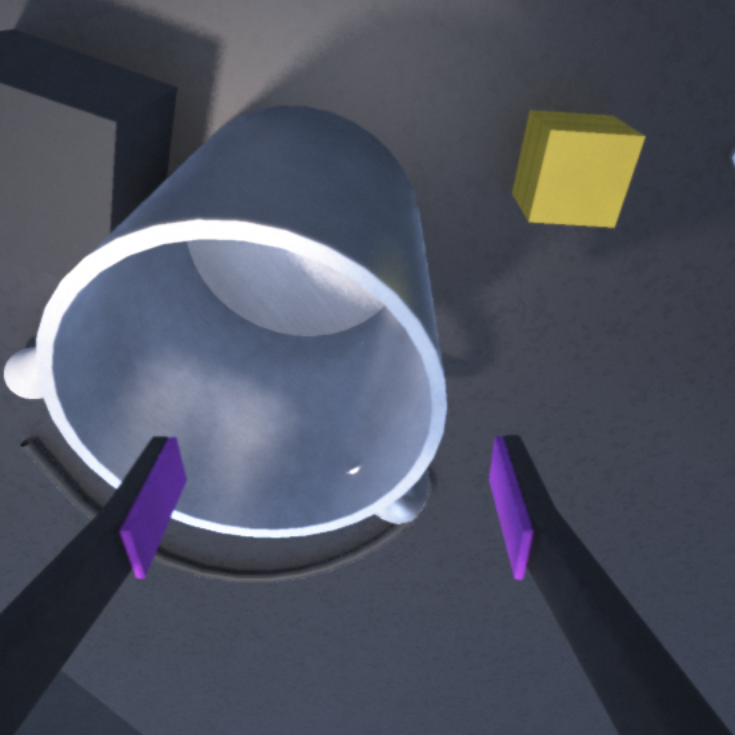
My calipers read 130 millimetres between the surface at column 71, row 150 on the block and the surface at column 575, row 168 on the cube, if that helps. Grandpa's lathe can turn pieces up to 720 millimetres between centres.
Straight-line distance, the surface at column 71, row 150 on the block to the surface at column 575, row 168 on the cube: 130 millimetres.
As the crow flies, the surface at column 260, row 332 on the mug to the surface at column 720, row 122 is 166 millimetres.
